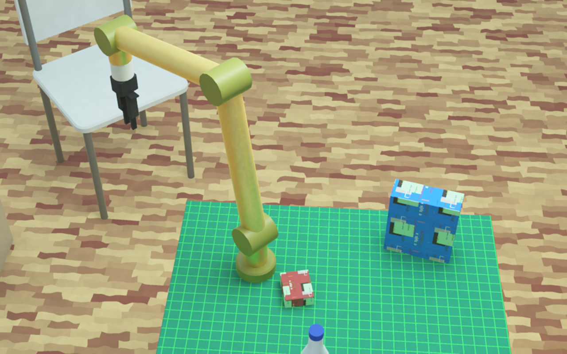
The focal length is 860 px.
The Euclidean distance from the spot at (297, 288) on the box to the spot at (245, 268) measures 0.14 metres.
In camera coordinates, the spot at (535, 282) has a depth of 3.01 metres.
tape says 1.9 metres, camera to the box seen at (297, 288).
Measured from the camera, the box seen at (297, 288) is 1.9 metres away.
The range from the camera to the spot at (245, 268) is 1.93 metres.
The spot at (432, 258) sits 1.99 metres from the camera.
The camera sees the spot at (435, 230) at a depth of 1.93 metres.
